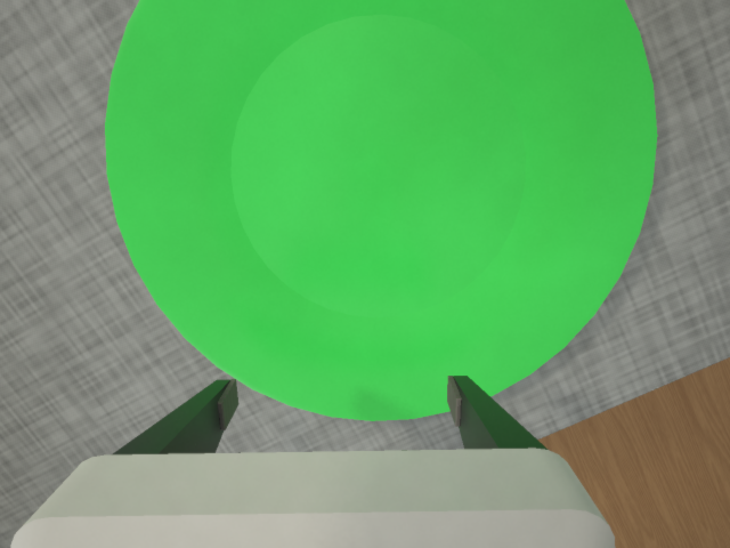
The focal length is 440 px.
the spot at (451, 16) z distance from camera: 18 centimetres
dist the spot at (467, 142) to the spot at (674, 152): 9.5 centimetres
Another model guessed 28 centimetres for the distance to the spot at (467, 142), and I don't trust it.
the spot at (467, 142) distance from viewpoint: 19.5 centimetres
